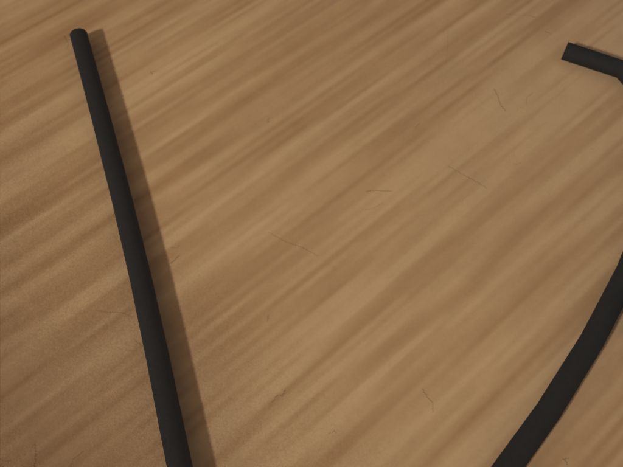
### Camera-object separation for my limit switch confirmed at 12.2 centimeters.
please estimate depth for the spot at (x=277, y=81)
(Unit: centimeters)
25.4 centimeters

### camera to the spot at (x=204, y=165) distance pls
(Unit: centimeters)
23.4 centimeters

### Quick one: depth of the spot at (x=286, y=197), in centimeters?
22.7 centimeters

